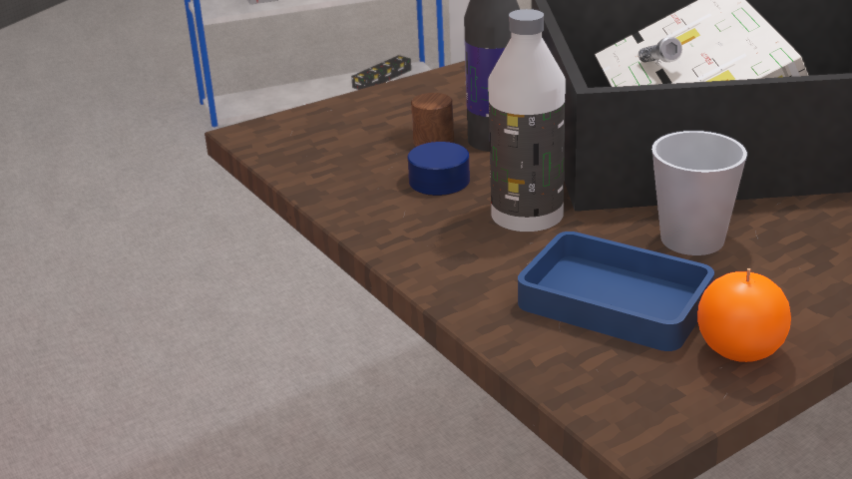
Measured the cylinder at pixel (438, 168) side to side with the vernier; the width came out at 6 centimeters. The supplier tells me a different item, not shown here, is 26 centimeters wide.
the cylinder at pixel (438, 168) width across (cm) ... 6
